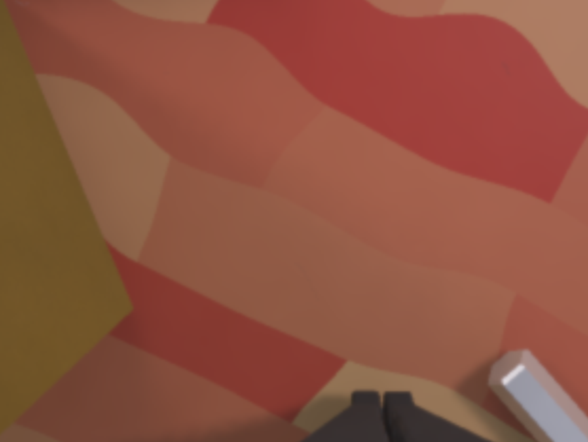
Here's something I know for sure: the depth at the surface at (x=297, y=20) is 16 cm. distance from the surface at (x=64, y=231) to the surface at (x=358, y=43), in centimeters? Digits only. 8.1
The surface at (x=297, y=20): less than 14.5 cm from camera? Nope
